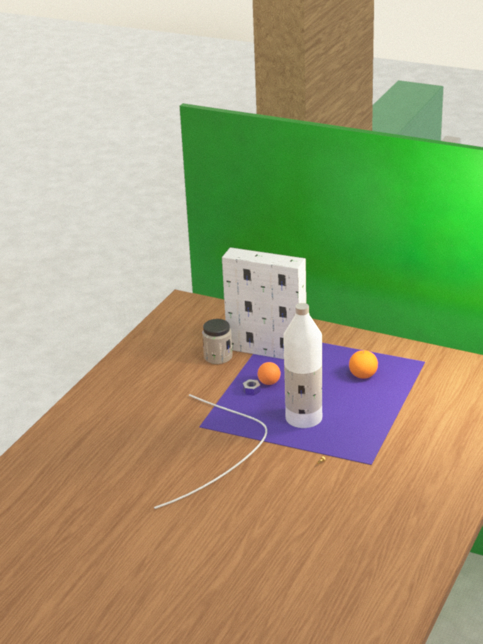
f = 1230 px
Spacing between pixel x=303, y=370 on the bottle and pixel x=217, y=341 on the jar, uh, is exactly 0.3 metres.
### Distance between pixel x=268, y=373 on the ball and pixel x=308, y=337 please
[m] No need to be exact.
Straight line: 0.2 metres.

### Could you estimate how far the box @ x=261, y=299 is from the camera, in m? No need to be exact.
The depth is 2.6 metres.

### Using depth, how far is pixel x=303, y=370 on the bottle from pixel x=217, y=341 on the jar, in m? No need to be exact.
Straight line: 0.3 metres.

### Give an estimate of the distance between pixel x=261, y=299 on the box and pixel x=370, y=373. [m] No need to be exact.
It comes to 0.3 metres.

